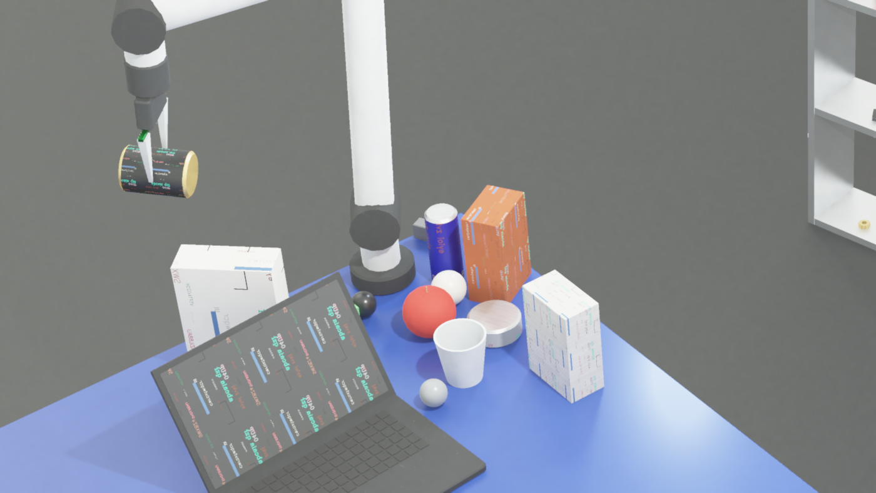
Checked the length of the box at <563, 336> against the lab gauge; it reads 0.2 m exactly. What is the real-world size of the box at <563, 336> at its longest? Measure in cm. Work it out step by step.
Physical size ~ 20.0 cm (your figure)
There's nothing to calculate: the length is 20.0 cm.
